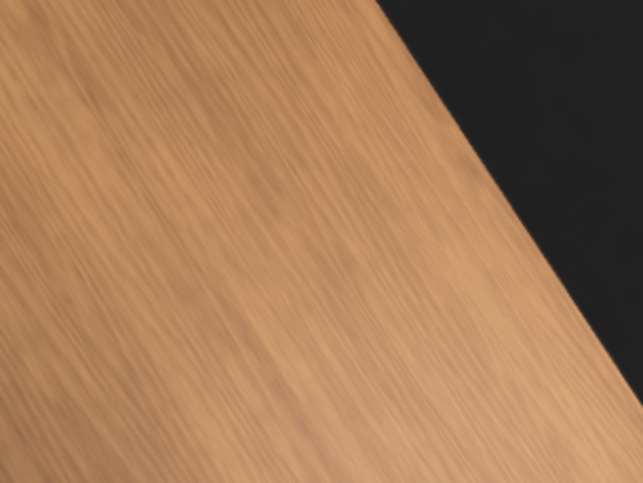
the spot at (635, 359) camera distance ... 75.4cm
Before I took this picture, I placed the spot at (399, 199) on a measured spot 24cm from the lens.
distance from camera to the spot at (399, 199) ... 24cm
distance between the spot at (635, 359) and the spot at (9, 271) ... 68.5cm
